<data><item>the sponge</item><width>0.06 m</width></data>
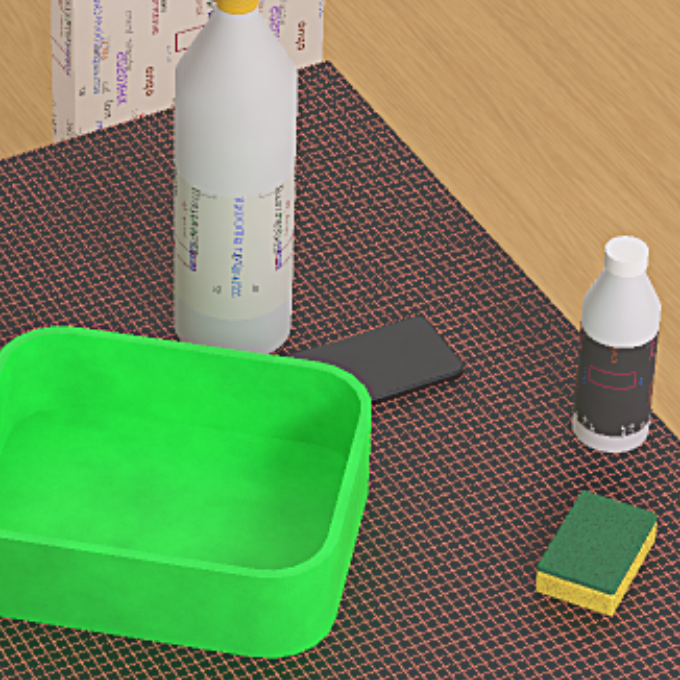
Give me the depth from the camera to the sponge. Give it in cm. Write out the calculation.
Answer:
Actual size ≈ 6.0 cm (given)
Edges: (557, 530), (635, 574)
Size in the image = √((635 - 557)² + (574 - 530)²) = 90 px
Focal length ≈ 3820 px
Depth = focal length × actual size / size in the image = 3820 × 6.0 / 90 = 254.7 cm
